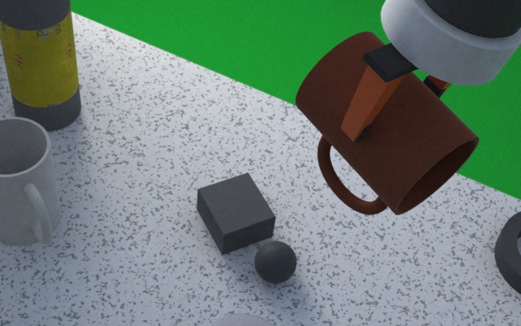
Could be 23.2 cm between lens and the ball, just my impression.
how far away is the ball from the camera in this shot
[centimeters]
81
